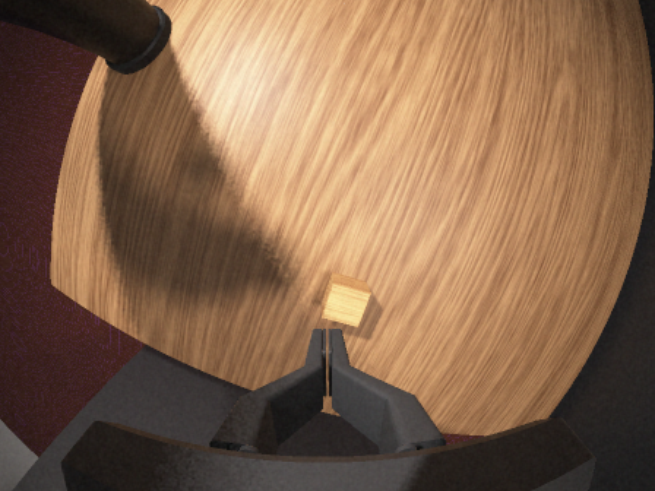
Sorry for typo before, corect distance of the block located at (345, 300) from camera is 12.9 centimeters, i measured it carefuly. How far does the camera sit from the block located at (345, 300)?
12.9 centimeters.
